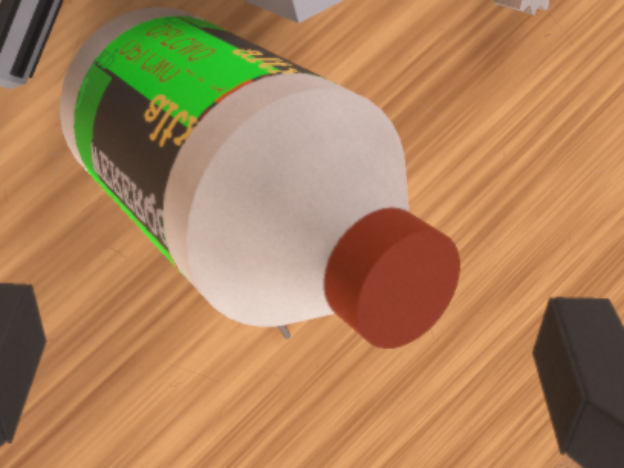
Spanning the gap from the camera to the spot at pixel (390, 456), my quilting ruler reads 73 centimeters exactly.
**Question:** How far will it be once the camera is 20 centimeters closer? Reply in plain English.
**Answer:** That comes to 53 centimeters.

